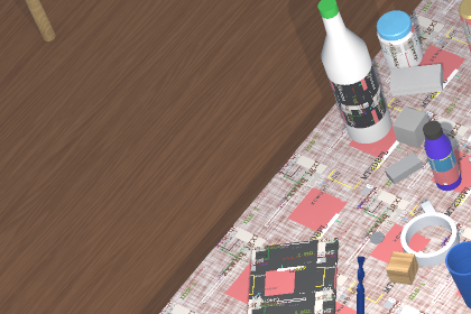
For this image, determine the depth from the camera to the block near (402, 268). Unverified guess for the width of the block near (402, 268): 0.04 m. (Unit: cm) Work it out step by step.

Actual span ≈ 4.9 cm
Edges: (387, 265), (417, 270)
Span in pixels = √((417 - 387)² + (270 - 265)²) = 30 px
Focal length ≈ 2640 px
Depth = focal length · actual span / span in pixels = 2640 · 4.9 / 30 = 431.2 cm
